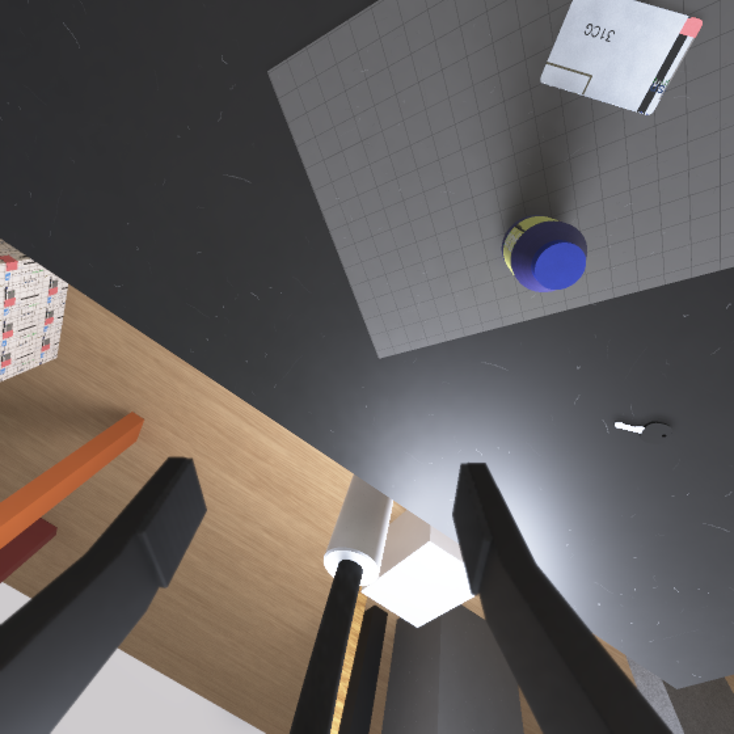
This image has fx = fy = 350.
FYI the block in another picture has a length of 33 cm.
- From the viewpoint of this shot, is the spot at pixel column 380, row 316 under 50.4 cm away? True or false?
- true
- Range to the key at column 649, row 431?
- 36.8 cm
